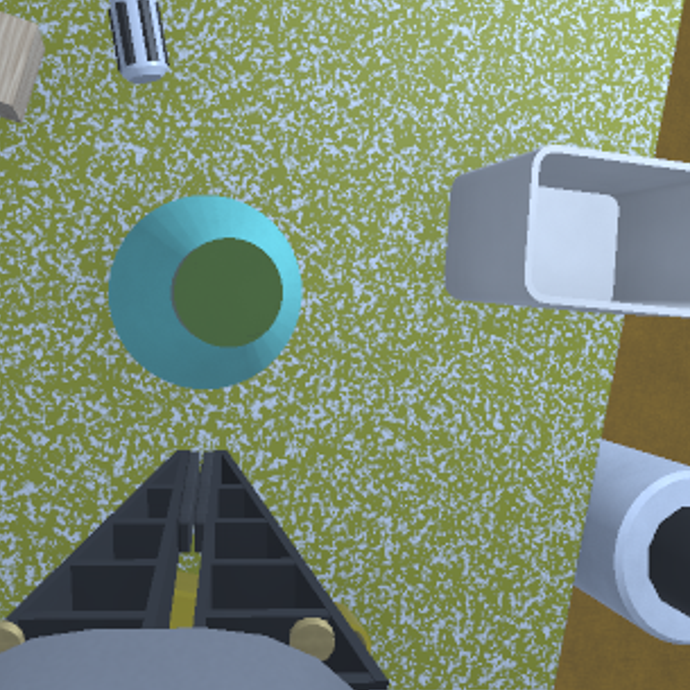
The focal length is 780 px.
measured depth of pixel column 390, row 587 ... 409mm.
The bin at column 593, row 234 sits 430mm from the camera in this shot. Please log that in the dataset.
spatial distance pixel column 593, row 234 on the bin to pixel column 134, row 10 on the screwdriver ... 264mm.
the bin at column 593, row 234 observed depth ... 430mm.
